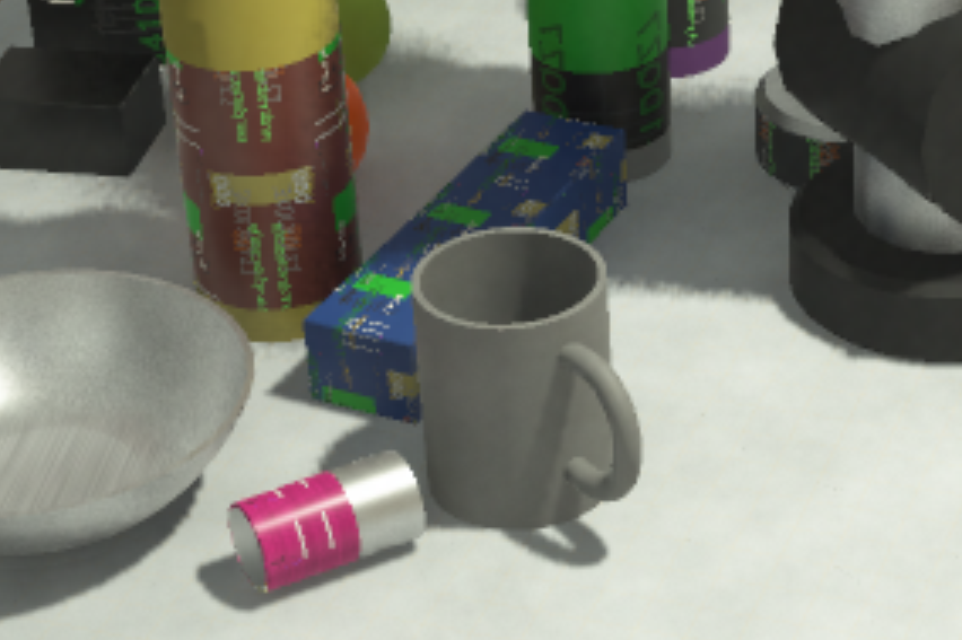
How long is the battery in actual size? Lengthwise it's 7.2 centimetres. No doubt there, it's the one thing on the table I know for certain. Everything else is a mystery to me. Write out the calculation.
Actual size ≈ 7.2 cm (your figure)
So the length is 7.2 cm.
